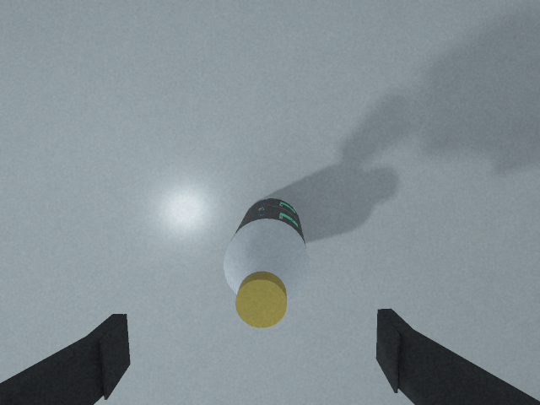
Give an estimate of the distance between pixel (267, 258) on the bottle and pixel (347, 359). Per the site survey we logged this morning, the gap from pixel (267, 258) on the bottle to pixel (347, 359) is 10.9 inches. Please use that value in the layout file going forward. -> 10.9 inches
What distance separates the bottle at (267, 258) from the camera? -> 8.9 inches
